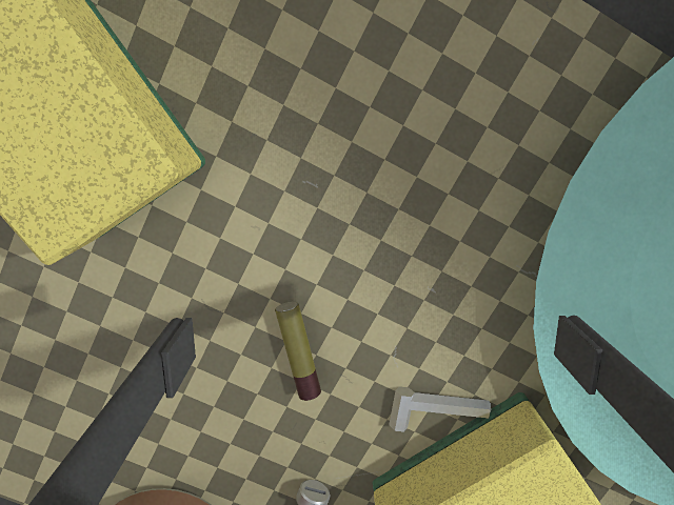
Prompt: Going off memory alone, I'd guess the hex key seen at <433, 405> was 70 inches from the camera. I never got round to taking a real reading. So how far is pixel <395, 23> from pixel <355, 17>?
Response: It comes to 0.6 inches.

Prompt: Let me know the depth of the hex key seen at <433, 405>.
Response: Looks like 8.8 inches.

